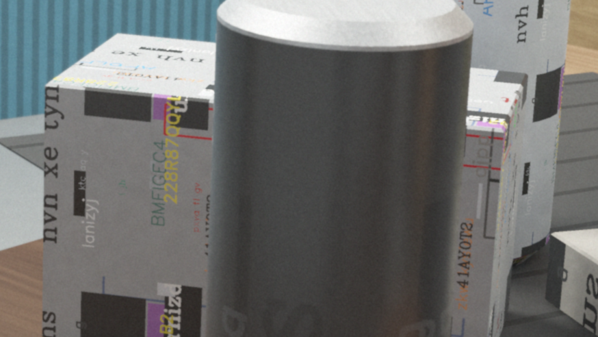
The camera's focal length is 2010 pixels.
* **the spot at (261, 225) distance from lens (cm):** 40.6
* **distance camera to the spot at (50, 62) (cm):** 427.5
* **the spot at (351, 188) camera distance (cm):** 39.9
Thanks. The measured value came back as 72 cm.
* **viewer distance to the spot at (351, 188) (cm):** 72
